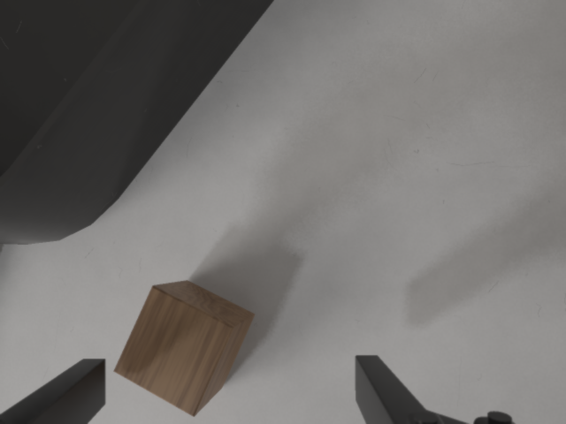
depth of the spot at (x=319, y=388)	161 mm
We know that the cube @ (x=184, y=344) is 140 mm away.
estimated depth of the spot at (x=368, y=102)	172 mm
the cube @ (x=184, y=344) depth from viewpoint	140 mm
